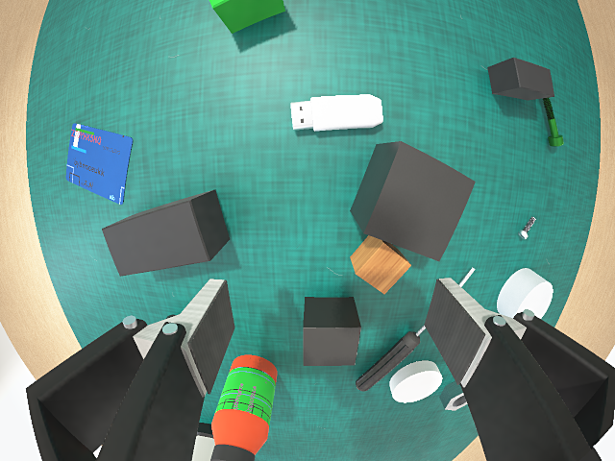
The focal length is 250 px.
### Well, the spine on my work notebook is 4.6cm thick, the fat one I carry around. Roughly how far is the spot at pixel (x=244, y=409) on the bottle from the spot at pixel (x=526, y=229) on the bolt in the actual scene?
Just about 26.3cm.

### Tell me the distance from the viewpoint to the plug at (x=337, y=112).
It's 13cm away.

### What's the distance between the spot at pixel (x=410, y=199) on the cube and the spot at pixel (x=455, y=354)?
Looks like 7cm.

